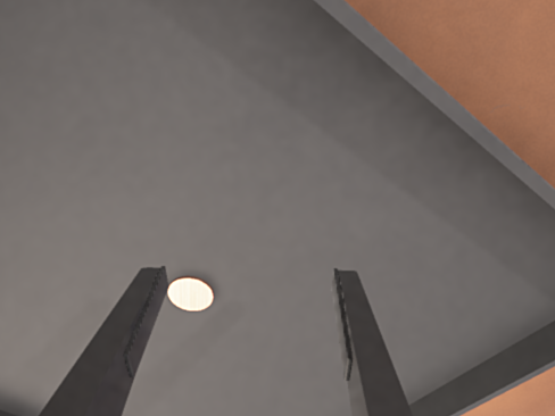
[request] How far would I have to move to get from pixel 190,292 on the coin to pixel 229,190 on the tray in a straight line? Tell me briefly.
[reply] Roughly 0.053 m.
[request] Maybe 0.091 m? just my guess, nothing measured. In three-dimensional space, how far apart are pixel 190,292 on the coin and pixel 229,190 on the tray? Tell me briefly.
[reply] Approximately 0.053 m.
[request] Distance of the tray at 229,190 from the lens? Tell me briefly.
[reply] The depth is 0.146 m.
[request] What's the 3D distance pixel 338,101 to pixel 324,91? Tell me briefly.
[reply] 0.005 m or so.
